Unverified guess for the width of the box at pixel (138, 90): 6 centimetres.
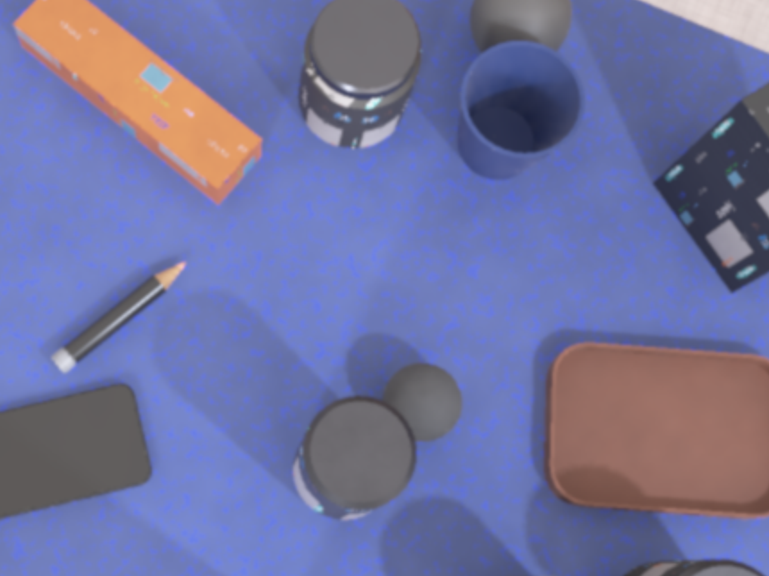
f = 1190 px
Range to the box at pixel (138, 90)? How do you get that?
Real size: about 5.1 cm
Edge pixels: (114, 118), (161, 60)
Size in the image = sqrt((161 - 114)^2 + (118 - 60)^2) = 75 px
Distance = focal length * real size / size in the image = 1190 * 5.1 / 75 = 80.9 cm
